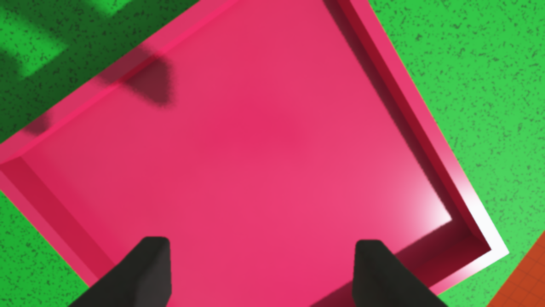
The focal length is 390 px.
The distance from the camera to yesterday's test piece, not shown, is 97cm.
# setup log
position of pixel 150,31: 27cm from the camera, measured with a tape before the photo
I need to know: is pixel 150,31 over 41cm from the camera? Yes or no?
No.

